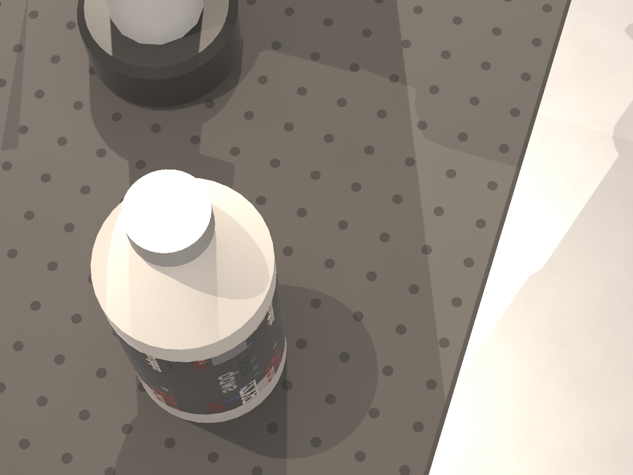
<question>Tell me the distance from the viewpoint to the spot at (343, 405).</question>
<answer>Approx. 570mm.</answer>
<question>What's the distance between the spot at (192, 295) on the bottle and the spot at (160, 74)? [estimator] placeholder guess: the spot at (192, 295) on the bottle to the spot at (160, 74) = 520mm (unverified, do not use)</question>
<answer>Approx. 170mm.</answer>
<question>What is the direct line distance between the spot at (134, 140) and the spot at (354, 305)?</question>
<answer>Approx. 131mm.</answer>
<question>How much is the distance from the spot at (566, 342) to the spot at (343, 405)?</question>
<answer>Approx. 808mm.</answer>
